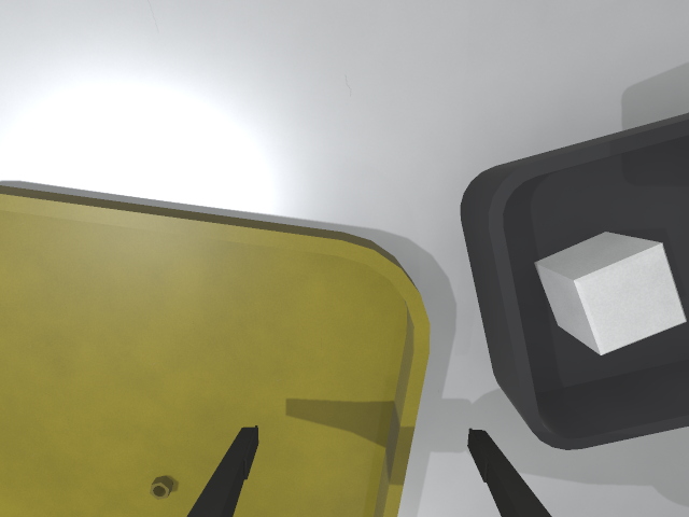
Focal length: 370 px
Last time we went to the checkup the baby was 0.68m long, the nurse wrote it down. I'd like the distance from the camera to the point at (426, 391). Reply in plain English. About 0.188m.
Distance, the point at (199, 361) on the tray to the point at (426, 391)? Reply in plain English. About 0.115m, straight-line.
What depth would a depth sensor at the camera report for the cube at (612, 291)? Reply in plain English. Looks like 0.138m.
